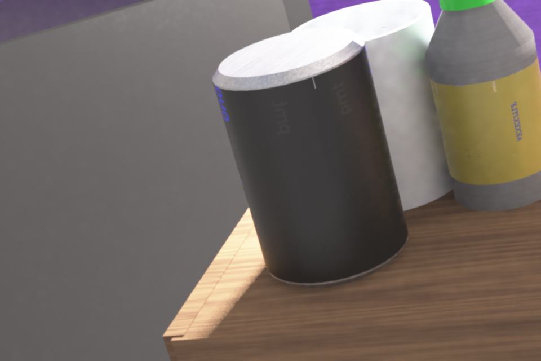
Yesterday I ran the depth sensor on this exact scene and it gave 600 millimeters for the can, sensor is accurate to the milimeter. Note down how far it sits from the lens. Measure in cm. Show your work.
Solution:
Depth = 60.0 cm (your figure)
So the depth is 60.0 cm.
